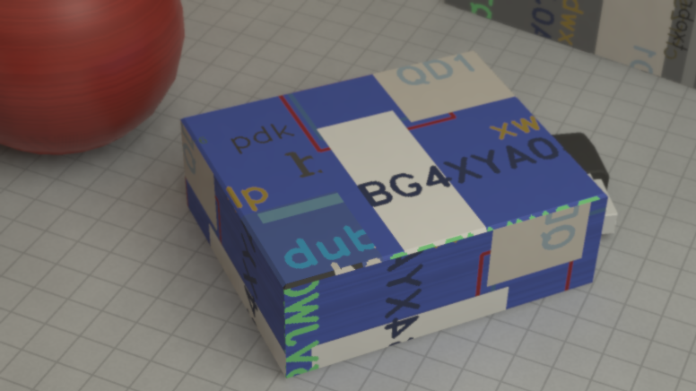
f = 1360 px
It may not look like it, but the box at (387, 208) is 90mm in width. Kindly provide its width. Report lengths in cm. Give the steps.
Actual span = 9.0 cm (from the question)
Answer: 9.0 cm
